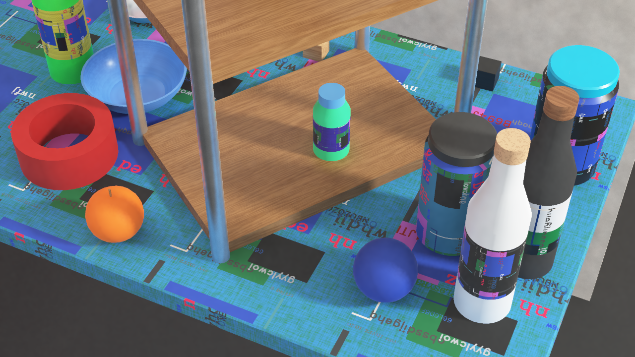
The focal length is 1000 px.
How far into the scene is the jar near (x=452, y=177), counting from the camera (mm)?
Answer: 992 mm
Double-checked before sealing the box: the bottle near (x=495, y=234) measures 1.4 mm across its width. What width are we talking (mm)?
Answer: About 58 mm, going by the photo. Is 1.4 mm a typo?
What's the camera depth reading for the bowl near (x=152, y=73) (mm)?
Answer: 1288 mm
